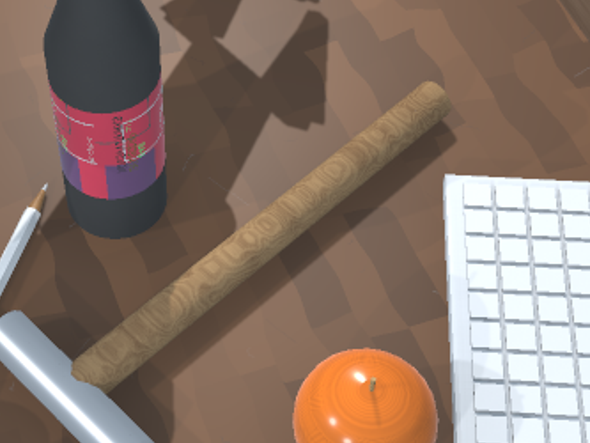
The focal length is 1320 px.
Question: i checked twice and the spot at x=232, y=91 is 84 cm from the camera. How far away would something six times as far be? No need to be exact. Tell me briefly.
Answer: That comes to 504 cm.

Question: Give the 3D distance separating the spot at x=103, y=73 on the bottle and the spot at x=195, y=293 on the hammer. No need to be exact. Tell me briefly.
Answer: I get 14 cm.

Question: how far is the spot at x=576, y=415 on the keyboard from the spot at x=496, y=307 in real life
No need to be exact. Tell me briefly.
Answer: Straight line: 7 cm.

